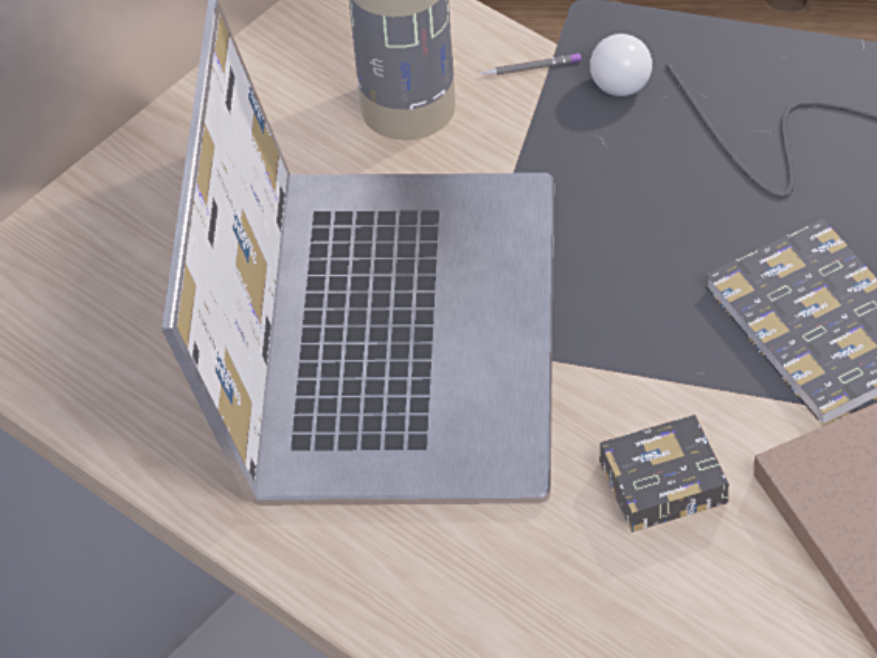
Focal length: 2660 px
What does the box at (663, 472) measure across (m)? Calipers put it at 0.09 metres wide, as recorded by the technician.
0.09 metres
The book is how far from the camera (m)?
approximately 2.32 metres
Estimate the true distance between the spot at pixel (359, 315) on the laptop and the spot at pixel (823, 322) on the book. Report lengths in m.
approximately 0.41 metres
